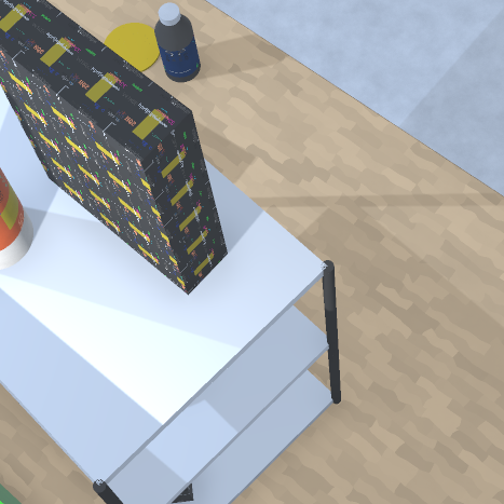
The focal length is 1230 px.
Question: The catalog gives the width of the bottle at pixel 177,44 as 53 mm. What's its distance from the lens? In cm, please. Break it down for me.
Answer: Physical size = 5.3 cm (from the question)
Edge pixels: (158, 46), (194, 38)
Size in the image = sqrt((194 - 158)**2 + (46 - 38)**2) = 37 px
Distance = focal length * physical size / size in the image = 1230 * 5.3 / 37 = 176.2 cm
